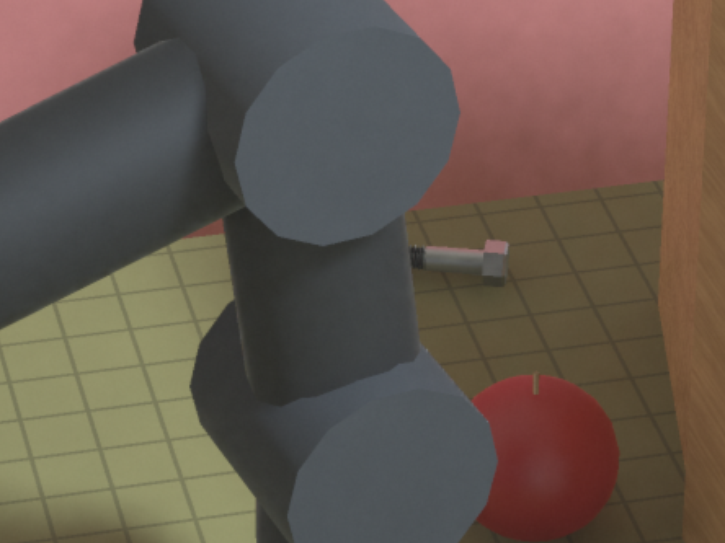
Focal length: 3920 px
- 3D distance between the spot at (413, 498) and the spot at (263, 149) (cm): 17
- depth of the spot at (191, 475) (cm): 170
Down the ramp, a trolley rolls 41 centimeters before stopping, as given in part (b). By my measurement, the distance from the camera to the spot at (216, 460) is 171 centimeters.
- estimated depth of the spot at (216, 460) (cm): 171
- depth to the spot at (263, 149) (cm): 132
